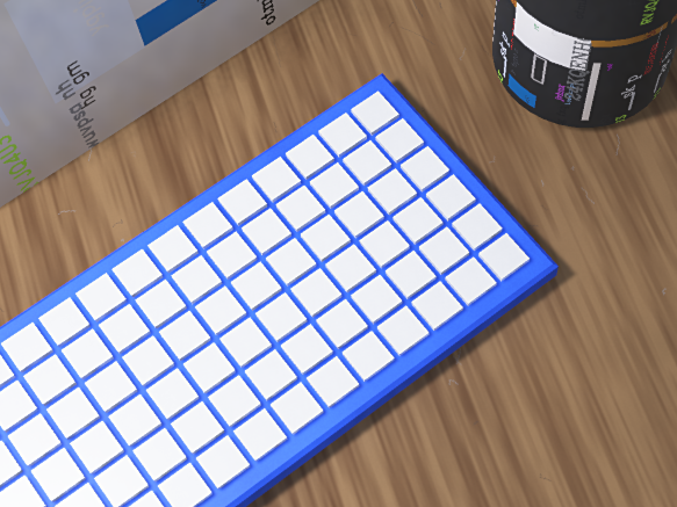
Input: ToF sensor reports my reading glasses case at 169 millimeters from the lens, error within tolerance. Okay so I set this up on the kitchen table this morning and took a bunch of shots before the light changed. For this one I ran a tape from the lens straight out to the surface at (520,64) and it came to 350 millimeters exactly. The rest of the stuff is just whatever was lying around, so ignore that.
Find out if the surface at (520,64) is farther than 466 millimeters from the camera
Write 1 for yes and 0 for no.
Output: 0
